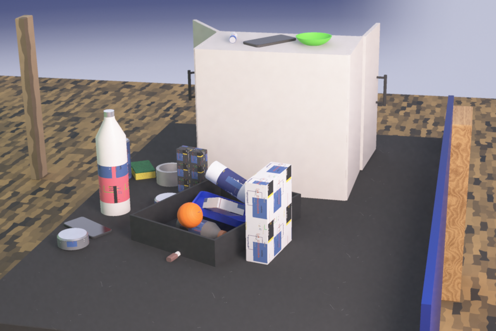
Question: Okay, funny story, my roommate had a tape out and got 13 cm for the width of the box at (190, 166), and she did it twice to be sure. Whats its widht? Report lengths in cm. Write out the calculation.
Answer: True size: about 13.0 cm (given)
No estimate is needed, so the answer is 13.0 cm.
